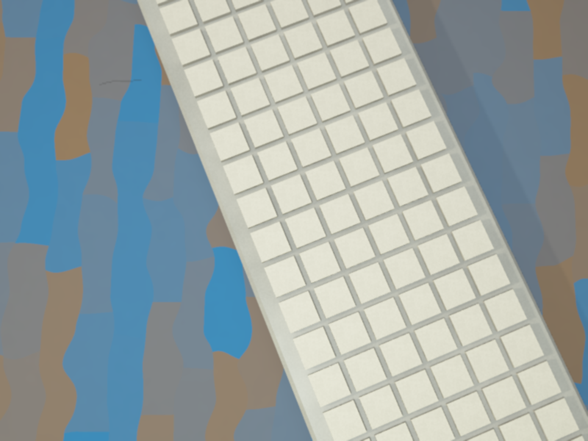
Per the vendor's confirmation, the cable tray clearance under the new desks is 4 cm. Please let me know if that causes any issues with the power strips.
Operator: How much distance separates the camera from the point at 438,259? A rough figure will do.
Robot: approximately 33 cm
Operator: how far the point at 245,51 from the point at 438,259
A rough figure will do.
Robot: approximately 15 cm
